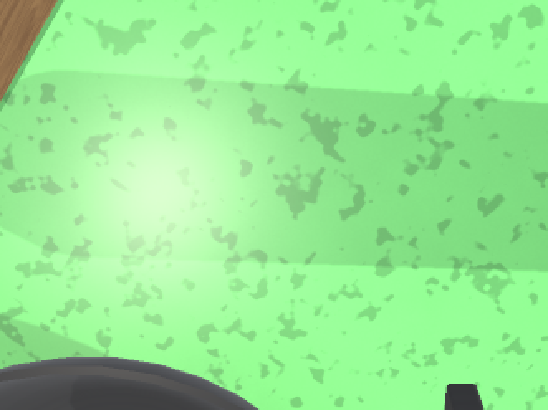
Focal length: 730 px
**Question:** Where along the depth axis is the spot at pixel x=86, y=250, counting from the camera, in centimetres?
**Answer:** 24.9 cm

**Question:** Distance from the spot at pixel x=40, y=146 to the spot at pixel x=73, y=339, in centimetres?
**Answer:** 7.2 cm

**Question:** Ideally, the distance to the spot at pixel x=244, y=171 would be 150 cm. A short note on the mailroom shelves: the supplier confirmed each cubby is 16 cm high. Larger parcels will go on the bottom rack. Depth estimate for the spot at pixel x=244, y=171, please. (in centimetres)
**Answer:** 23.7 cm

